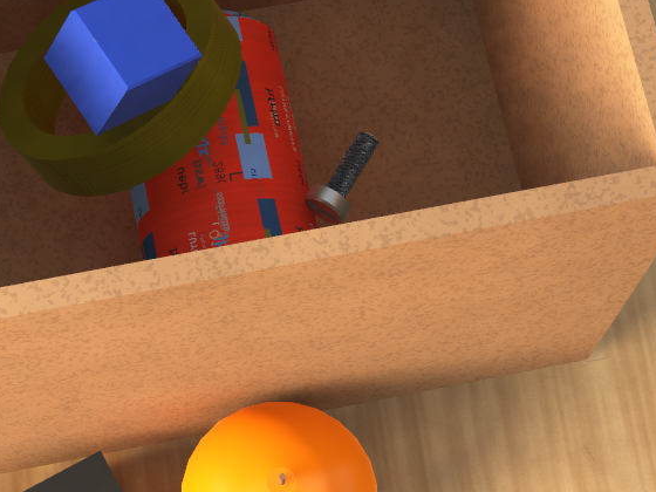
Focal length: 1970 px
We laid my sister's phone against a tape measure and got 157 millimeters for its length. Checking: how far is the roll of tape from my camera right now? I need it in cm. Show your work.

True size ~ 9.6 cm
Opposite edges: (28, 162), (213, 0)
Size in the image = sqrt((213 - 28)**2 + (162 - 0)**2) = 246 px
Distance = focal length * true size / size in the image = 1970 * 9.6 / 246 = 76.9 cm
